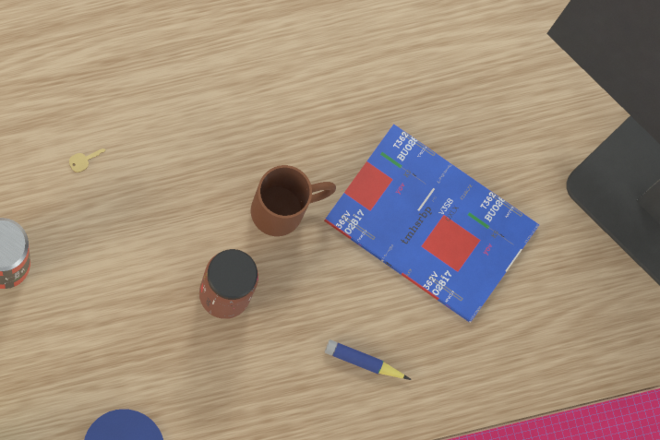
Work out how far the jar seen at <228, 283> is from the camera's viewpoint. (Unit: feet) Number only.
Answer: 8.4
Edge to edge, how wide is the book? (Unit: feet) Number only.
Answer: 0.5
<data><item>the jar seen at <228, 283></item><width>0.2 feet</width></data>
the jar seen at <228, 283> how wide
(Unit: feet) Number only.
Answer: 0.2
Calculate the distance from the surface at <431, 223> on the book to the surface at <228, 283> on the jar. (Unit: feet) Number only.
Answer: 1
